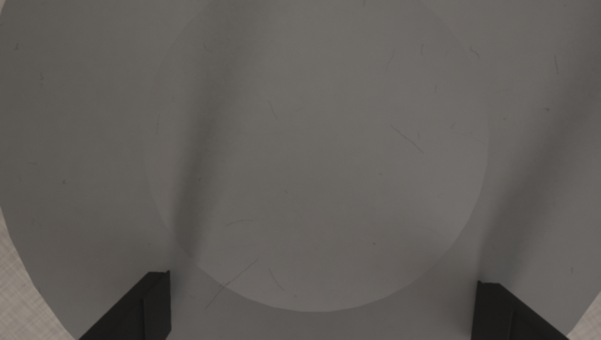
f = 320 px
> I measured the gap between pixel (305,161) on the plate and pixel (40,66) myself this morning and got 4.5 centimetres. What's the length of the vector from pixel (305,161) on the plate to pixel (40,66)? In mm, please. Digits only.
45
